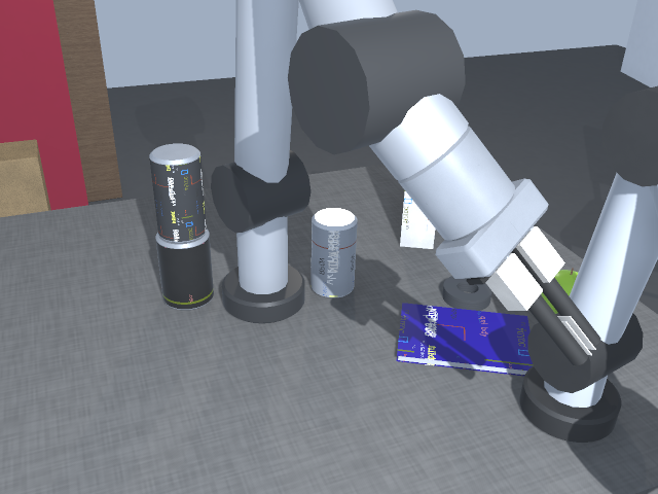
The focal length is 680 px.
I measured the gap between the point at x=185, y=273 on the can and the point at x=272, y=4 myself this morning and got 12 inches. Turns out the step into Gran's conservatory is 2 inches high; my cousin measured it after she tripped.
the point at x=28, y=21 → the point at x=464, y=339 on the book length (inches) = 78
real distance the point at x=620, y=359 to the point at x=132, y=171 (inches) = 102
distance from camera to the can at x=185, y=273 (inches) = 29
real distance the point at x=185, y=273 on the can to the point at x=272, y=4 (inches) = 12
